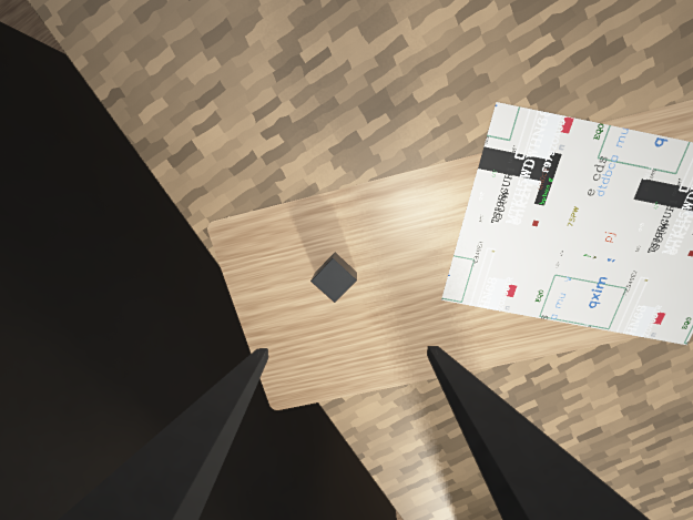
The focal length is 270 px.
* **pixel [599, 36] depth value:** 24.8 cm
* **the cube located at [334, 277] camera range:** 27.1 cm
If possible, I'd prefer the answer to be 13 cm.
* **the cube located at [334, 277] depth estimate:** 27.1 cm
